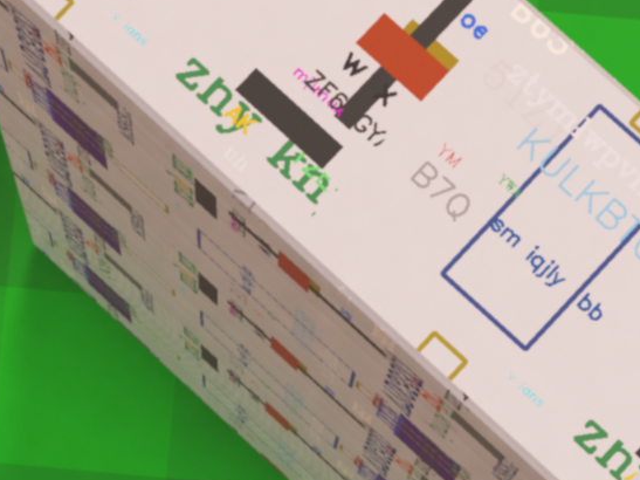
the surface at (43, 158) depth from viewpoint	438 millimeters
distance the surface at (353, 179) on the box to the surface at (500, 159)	15 millimeters
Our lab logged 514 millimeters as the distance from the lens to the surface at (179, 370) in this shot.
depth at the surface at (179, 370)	514 millimeters
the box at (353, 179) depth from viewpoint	349 millimeters
